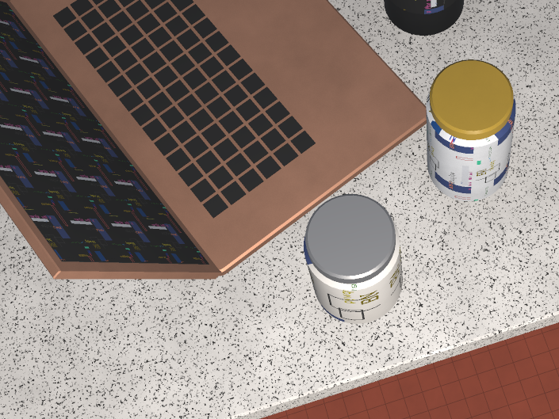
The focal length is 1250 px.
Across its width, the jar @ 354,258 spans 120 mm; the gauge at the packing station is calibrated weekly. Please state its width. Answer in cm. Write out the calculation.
Actual size = 12.0 cm (your figure)
So the width is 12.0 cm.
